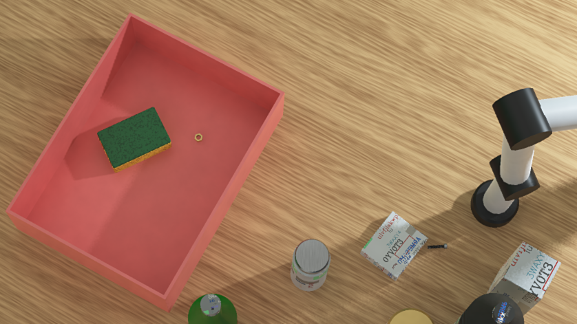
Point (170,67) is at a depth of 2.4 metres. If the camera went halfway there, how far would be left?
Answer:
That comes to 1.2 metres.
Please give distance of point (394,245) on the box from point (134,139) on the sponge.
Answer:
Straight line: 0.48 metres.
